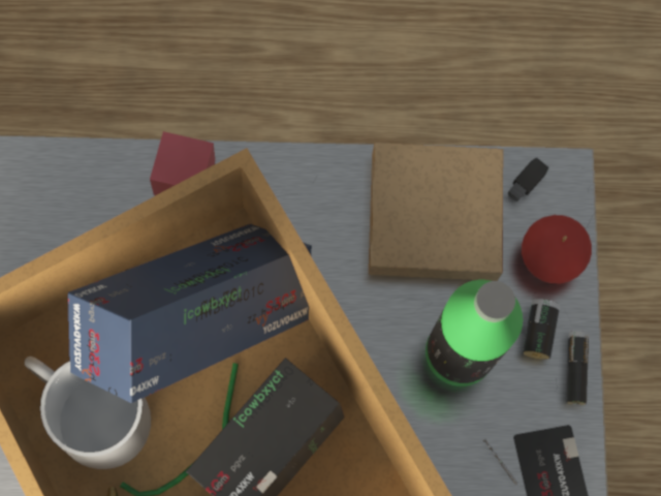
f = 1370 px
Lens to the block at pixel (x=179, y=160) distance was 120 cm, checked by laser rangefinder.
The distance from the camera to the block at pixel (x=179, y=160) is 120 cm.
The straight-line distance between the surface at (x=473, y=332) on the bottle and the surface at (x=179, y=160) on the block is 31.6 cm.
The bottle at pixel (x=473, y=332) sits 105.5 cm from the camera.
